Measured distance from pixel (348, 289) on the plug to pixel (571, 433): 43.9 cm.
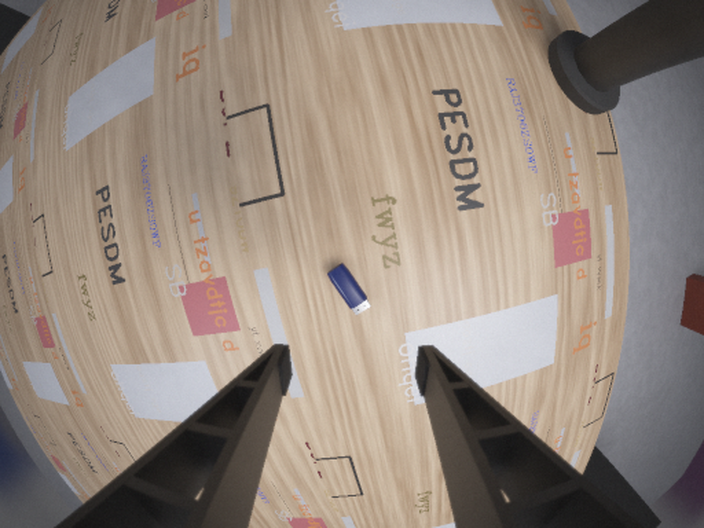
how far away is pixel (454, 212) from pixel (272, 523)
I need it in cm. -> I get 56.8 cm.
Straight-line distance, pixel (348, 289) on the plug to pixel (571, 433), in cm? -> 43.9 cm
